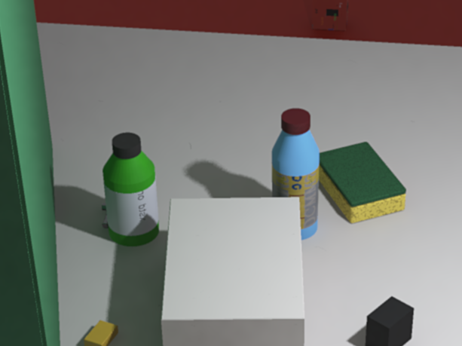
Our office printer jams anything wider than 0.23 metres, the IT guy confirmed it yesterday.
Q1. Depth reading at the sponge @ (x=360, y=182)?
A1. roughly 1.5 metres

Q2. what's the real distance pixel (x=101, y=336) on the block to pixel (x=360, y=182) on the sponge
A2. roughly 0.35 metres

